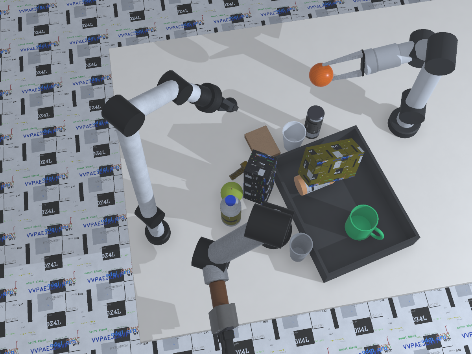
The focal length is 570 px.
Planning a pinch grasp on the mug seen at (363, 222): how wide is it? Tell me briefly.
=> Width-wise, the mug seen at (363, 222) comes in at 10 cm.
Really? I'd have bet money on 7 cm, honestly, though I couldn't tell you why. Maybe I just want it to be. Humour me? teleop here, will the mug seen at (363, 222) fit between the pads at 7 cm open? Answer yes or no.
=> no
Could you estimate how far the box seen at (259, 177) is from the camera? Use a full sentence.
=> The camera is separated from the box seen at (259, 177) by 157 cm.
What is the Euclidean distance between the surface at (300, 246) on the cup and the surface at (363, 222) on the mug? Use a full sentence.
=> The 3D distance between the surface at (300, 246) on the cup and the surface at (363, 222) on the mug comes to 21 cm.
